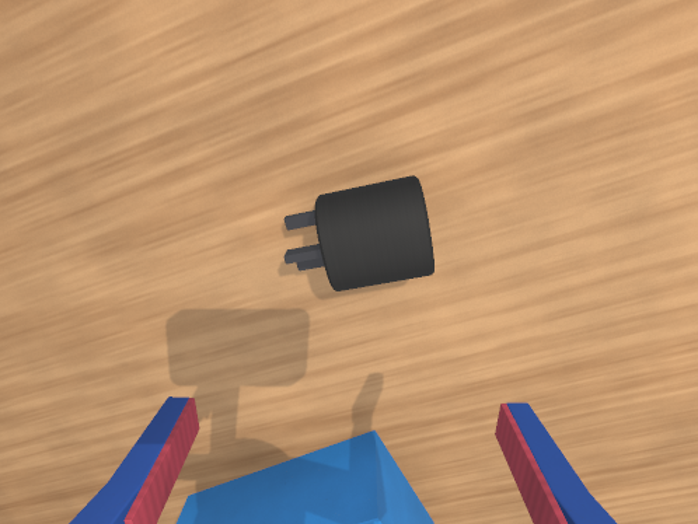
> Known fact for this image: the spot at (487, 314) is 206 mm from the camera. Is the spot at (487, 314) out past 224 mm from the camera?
no
